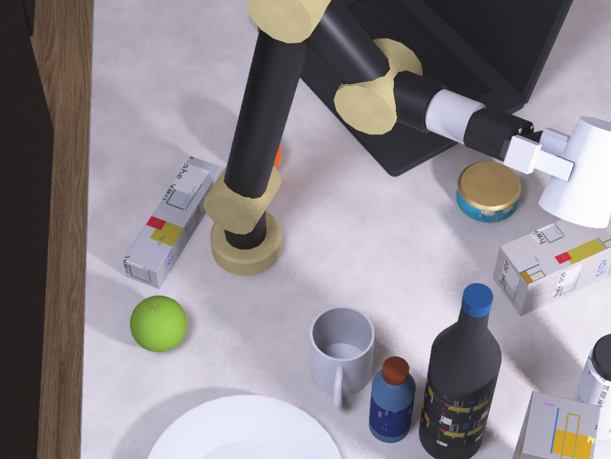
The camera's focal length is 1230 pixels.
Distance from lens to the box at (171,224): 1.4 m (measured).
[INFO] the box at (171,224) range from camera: 1.4 m.
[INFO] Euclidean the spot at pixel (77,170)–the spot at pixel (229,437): 1.2 m.
